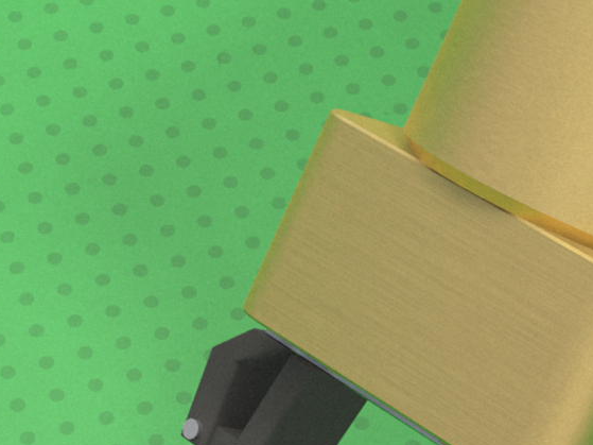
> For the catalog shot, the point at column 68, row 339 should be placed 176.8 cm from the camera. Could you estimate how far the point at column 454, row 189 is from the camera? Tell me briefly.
Measured from the camera, the point at column 454, row 189 is 61.8 cm away.
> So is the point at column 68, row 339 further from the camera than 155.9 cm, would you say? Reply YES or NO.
NO
